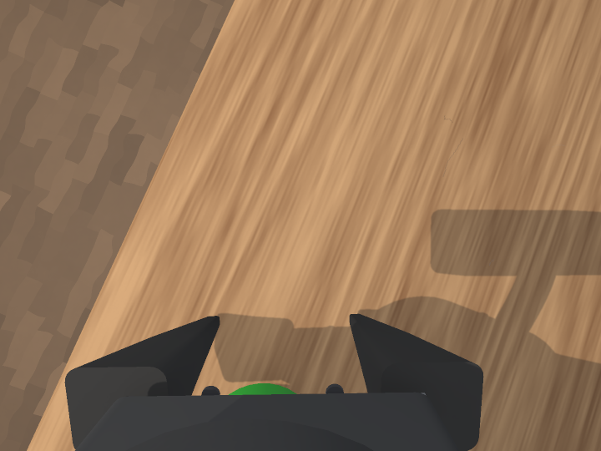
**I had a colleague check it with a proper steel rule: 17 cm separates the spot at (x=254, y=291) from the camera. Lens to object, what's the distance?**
17 cm.

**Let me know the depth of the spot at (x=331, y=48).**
18.2 cm.

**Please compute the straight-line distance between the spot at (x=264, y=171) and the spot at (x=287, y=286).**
6.1 cm.

